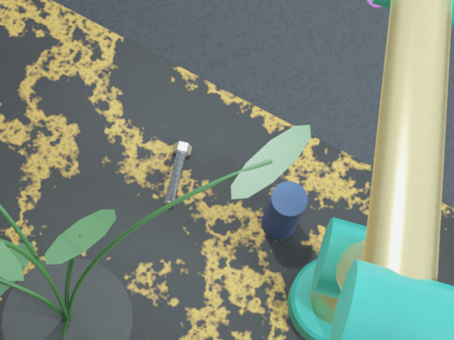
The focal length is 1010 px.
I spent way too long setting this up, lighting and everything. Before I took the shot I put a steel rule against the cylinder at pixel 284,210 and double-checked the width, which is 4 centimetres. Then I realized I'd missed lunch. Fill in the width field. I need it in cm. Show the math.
True size = 4.0 cm (from the question)
There's nothing to calculate: the width is 4.0 cm.
